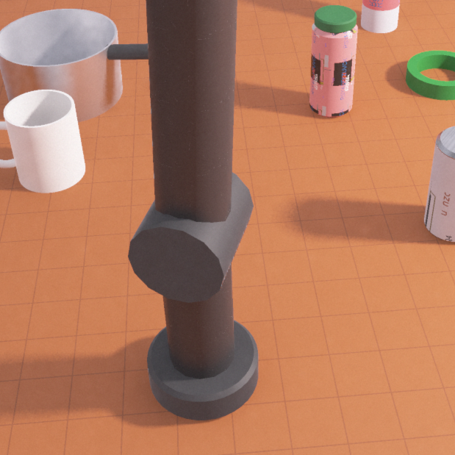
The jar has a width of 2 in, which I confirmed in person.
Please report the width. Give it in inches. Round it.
2 in

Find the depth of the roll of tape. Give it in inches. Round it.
40 in

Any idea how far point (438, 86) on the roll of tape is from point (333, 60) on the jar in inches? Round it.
6 in

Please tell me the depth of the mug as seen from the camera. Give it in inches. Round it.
33 in

